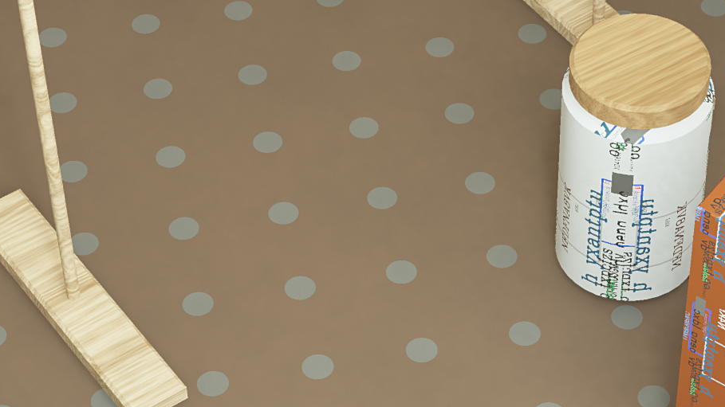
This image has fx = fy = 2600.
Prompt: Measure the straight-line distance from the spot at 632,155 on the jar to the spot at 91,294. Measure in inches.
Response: I'd say 11 in.

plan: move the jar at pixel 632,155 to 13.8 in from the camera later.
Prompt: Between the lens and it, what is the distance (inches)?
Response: About 47.1 in from the camera.

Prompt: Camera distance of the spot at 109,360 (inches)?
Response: It's about 49.2 in away.

